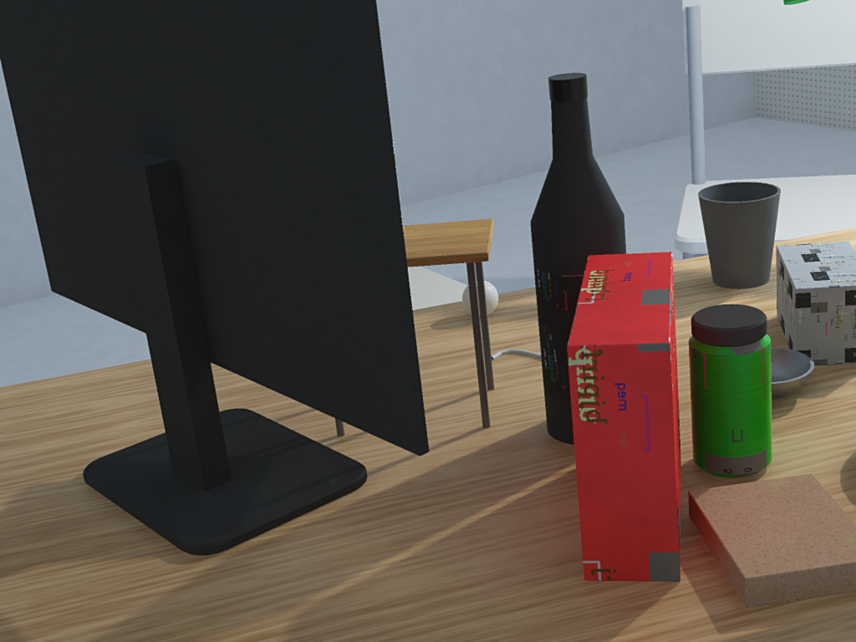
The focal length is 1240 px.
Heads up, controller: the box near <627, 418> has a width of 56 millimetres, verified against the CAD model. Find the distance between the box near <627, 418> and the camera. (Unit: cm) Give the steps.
True span = 5.6 cm (given)
Endpoints: (572, 420), (679, 416)
Apparent span = sqrt((679 - 572)^2 + (420 - 416)^2) = 107 px
Depth = focal length * true span / apparent span = 1240 * 5.6 / 107 = 64.9 cm
